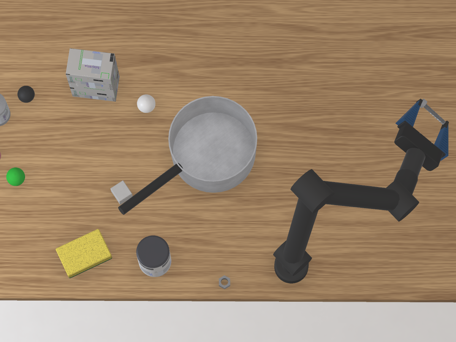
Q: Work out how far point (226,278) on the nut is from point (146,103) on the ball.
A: about 0.45 meters
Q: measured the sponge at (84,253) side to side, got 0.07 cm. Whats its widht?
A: I think there's been a mix-up: it looks like 0.07 meters, not 0.07 cm.
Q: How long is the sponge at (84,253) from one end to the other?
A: about 0.11 meters
